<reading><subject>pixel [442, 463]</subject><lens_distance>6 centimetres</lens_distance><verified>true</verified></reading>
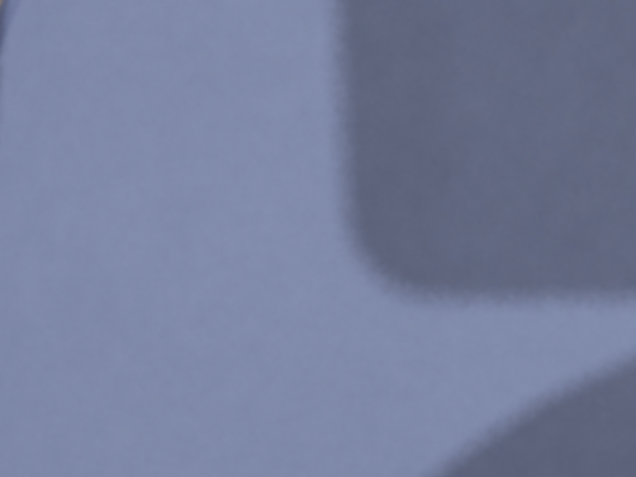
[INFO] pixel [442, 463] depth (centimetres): 6
